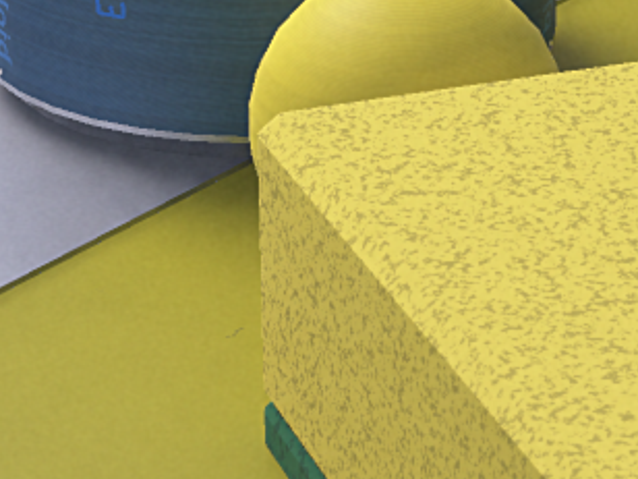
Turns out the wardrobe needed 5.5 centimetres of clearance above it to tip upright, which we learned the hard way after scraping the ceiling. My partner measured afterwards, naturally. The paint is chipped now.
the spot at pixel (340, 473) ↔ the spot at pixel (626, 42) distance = 15.8 centimetres.
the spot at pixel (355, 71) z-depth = 36.6 centimetres.
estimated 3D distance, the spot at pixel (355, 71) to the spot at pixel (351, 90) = 0.2 centimetres.
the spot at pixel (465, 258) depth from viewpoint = 29.9 centimetres.
